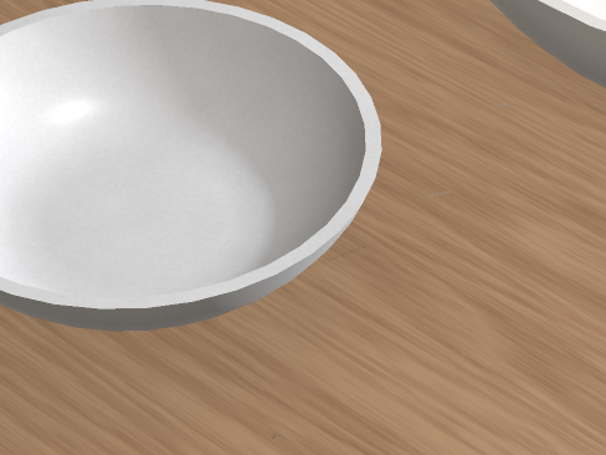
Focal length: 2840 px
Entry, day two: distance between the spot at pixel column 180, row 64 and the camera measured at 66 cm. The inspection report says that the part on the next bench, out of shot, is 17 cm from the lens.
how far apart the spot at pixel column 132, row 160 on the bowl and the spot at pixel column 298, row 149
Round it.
It comes to 4 cm.

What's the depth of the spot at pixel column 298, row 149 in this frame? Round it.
64 cm.

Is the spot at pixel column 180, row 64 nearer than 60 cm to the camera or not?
no

